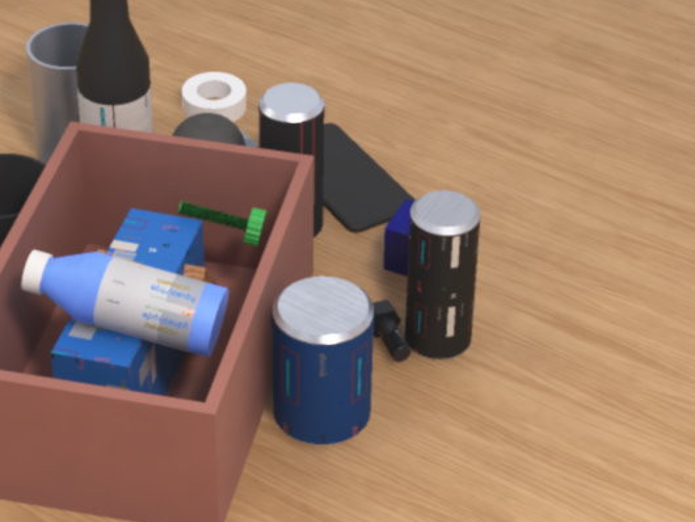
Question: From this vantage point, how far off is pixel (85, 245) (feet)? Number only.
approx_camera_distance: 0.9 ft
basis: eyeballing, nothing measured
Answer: 5.5

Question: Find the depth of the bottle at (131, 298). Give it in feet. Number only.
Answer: 4.7

